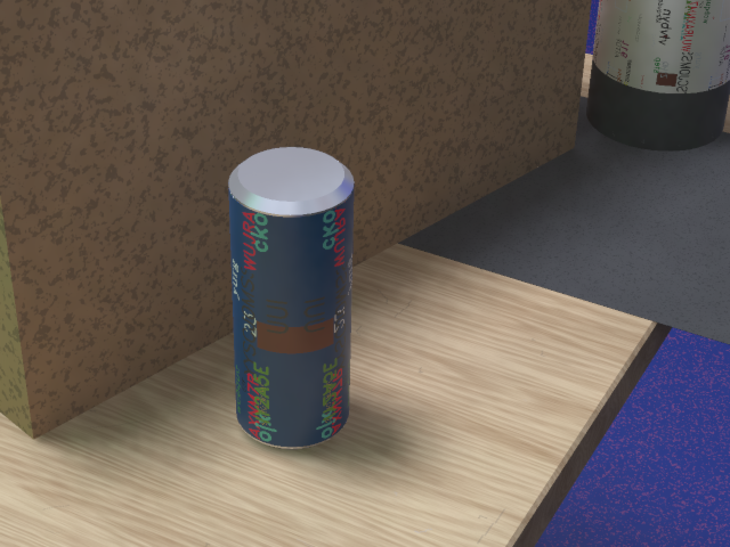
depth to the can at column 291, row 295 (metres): 0.627
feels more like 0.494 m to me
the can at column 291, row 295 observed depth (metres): 0.627
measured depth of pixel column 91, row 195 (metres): 0.645
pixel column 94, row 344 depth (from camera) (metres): 0.685
